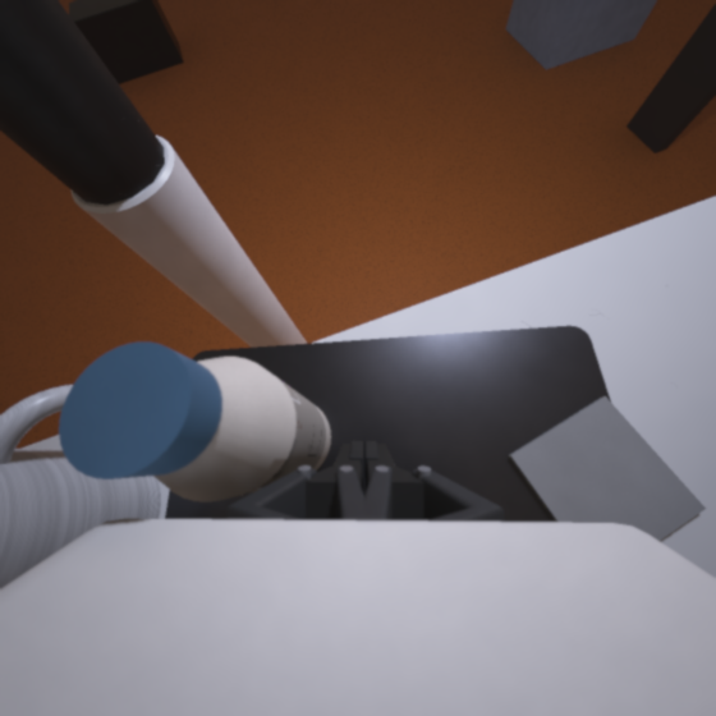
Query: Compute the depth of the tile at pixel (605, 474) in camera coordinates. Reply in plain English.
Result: Approximately 15.2 cm.
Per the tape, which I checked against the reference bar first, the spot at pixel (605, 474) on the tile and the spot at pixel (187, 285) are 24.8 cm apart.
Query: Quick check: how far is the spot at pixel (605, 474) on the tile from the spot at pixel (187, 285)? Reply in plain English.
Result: I get 24.8 cm.
